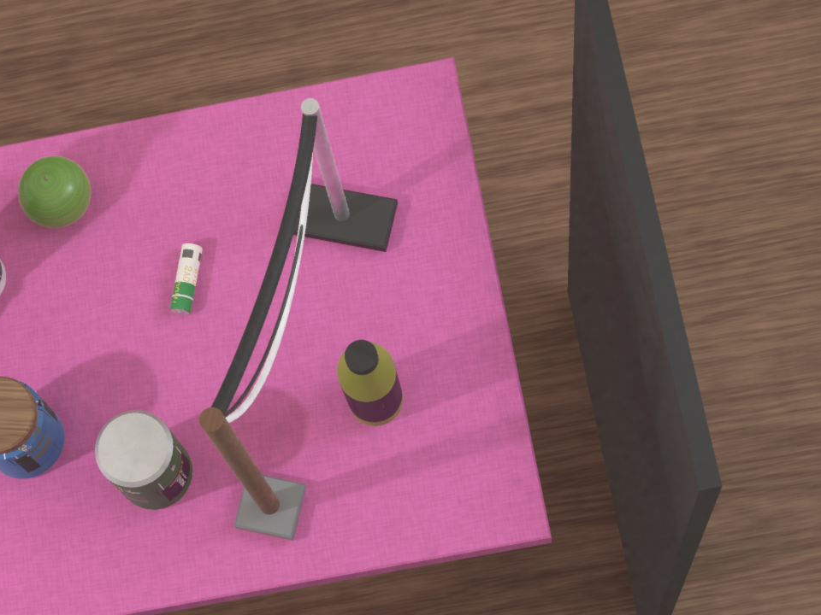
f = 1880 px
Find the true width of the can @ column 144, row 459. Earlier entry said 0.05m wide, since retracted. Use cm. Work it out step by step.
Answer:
Depth ≈ 174.3 cm
Edges: (116, 487), (171, 432)
Size in the image = √((171 - 116)² + (487 - 432)²) = 78 px
Actual size = depth × size in the image / focal length = 174.3 × 78 / 1880 = 7.2 cm
